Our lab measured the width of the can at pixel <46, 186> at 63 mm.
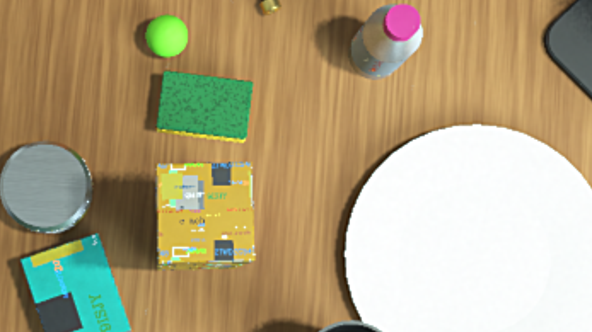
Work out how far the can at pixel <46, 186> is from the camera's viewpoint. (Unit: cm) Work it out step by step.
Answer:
Actual span = 6.3 cm (given)
Endpoints: (0, 187), (92, 187)
Apparent span = 92 - 0 = 92 px
Focal length ≈ 1000 px
Depth = focal length * actual span / apparent span = 1000 * 6.3 / 92 = 68.5 cm
